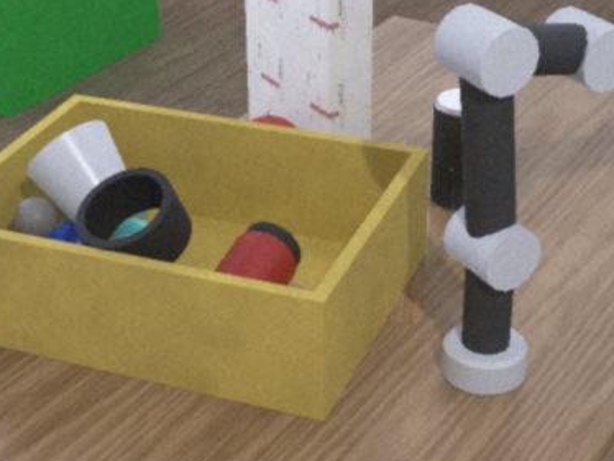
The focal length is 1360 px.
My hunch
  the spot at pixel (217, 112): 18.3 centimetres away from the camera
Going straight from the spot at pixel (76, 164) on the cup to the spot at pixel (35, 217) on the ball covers 6.4 centimetres.
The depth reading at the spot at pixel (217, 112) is 351.4 centimetres.
